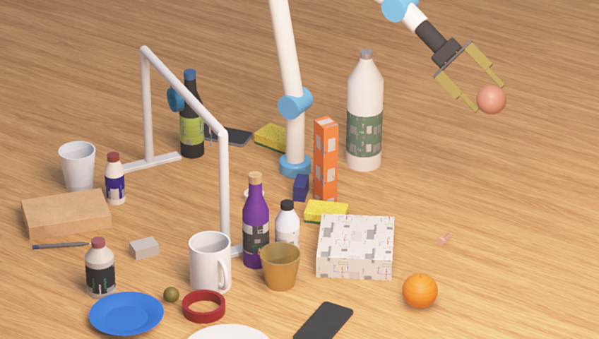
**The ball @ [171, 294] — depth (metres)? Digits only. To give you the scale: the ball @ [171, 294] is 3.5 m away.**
3.5

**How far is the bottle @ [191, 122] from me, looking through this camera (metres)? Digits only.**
4

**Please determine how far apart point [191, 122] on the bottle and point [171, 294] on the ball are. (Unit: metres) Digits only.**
0.63

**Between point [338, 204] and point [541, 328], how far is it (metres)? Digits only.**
0.61

